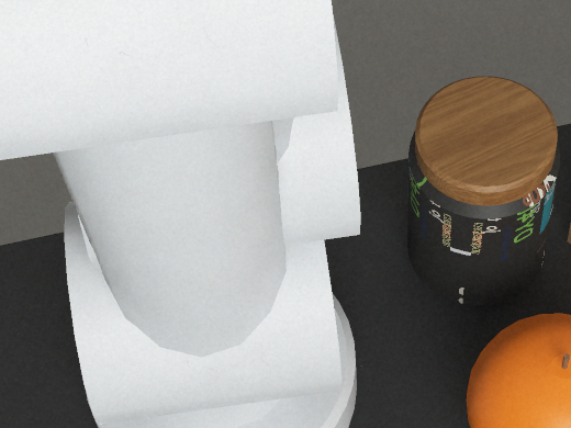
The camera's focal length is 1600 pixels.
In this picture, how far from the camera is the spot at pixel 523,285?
Estimated at 79 centimeters.

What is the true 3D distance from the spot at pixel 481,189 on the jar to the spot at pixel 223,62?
Roughly 32 centimeters.

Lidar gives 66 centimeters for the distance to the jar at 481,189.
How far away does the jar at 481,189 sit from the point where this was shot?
The depth is 66 centimeters.

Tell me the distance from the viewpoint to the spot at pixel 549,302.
74 centimeters from the camera.

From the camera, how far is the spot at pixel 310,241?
The camera is 61 centimeters from the spot at pixel 310,241.

